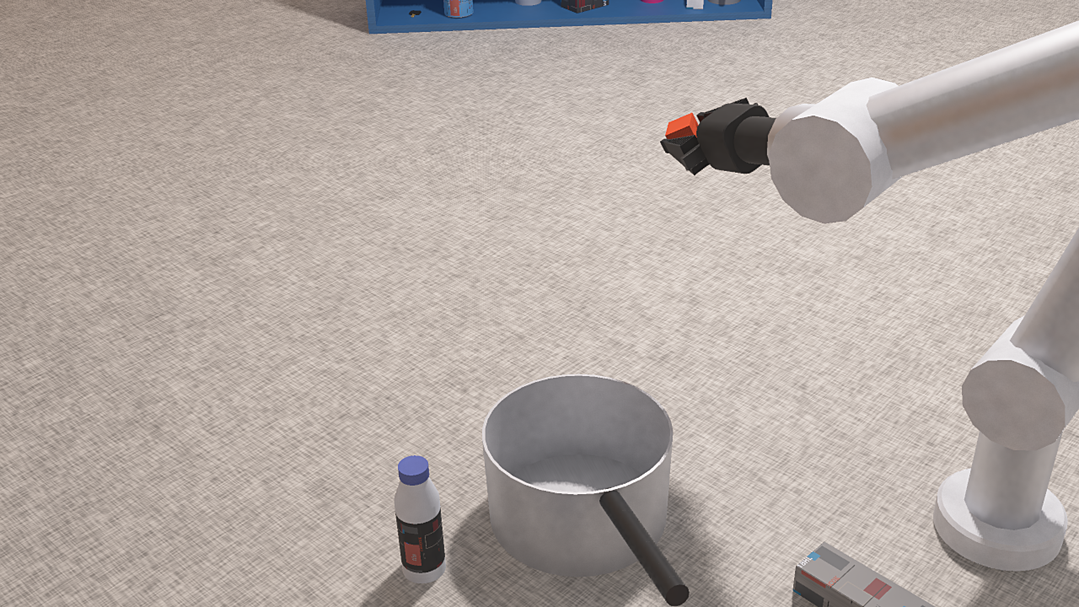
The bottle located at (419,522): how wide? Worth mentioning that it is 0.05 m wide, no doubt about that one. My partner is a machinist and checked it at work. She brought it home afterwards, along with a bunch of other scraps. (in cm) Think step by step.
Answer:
Physical span = 5.0 cm, as given
No estimate is needed, so the answer is 5.0 cm.
